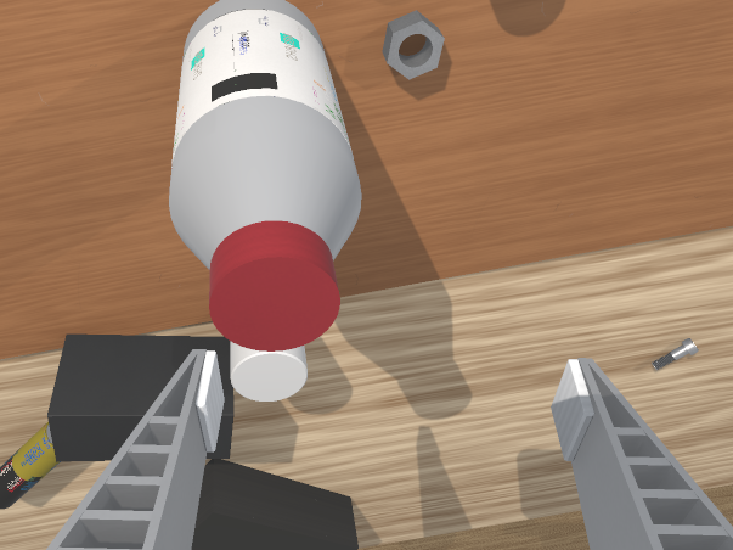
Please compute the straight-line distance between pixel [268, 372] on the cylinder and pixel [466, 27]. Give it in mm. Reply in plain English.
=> Around 166 millimeters.
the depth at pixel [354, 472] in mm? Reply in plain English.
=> Its depth is about 447 millimeters.
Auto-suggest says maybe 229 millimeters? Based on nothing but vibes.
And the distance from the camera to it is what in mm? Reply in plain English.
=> Somewhere near 447 millimeters.
